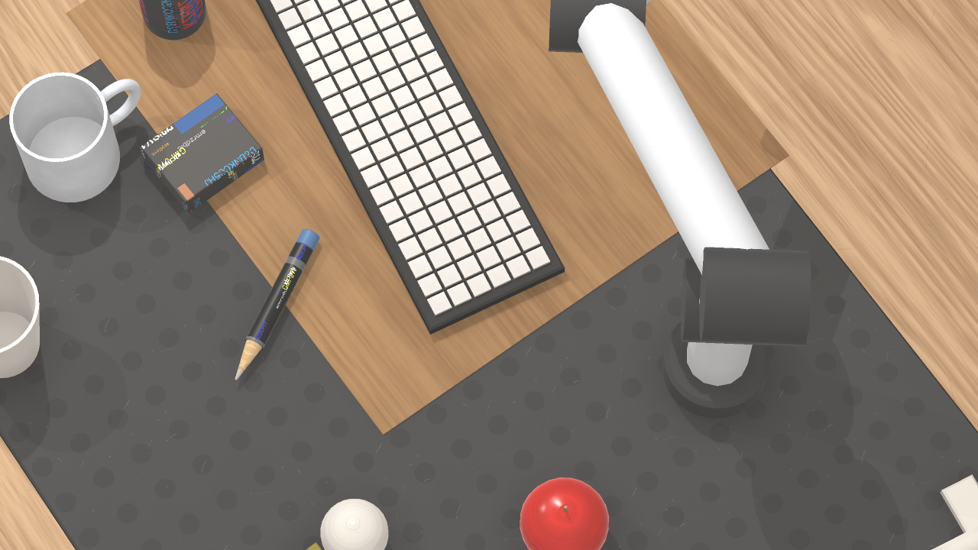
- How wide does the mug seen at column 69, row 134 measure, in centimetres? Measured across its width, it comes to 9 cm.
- 9 cm.
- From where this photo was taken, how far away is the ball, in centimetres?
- 237 cm.
